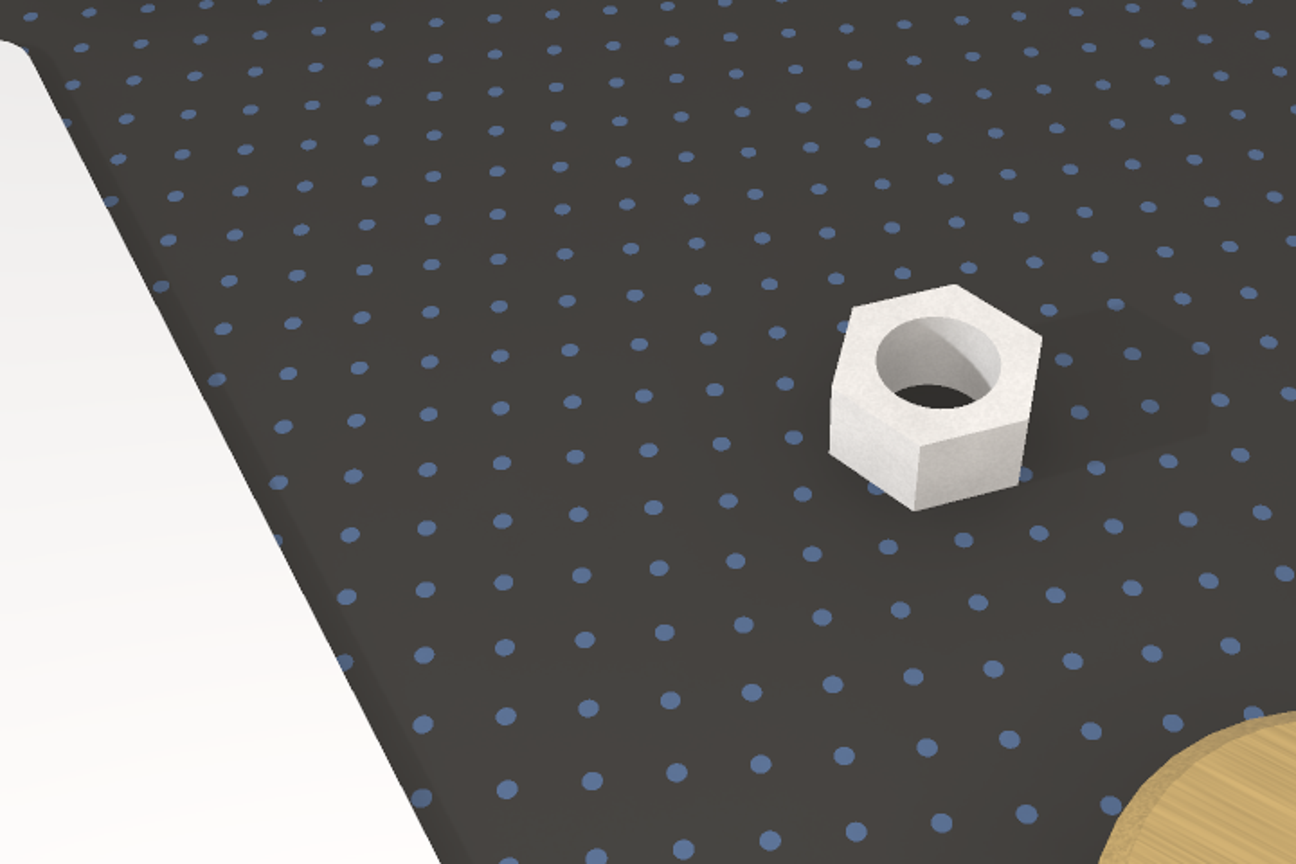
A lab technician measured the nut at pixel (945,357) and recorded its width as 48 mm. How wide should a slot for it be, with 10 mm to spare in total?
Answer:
58 mm
